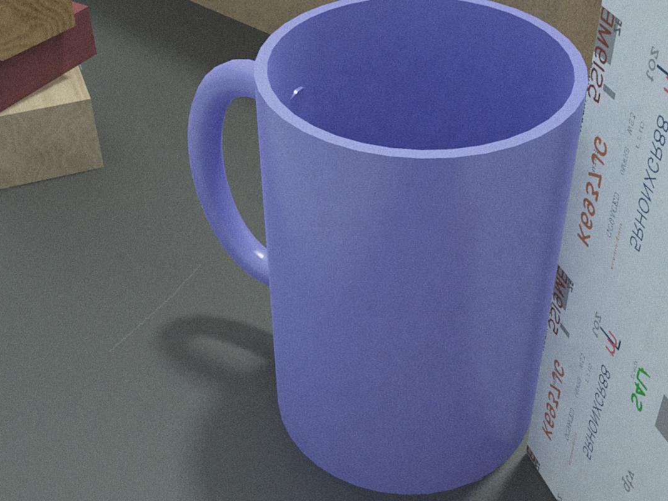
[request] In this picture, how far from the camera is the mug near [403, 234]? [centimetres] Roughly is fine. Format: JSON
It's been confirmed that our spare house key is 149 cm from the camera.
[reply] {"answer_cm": 22}
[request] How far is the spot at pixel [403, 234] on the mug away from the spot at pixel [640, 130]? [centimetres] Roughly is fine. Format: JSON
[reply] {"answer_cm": 5}
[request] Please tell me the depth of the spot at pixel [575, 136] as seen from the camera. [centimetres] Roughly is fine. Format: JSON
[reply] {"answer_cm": 23}
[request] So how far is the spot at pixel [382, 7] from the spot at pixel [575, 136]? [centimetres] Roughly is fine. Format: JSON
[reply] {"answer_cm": 7}
